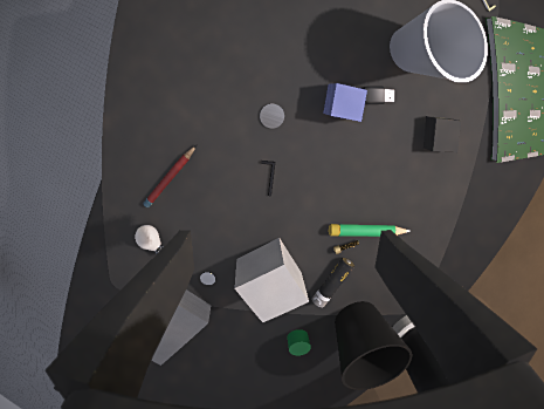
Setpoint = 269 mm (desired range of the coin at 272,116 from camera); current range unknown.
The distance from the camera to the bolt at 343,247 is 322 mm.
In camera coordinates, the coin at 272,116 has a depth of 270 mm.
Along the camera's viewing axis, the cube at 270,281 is 275 mm out.
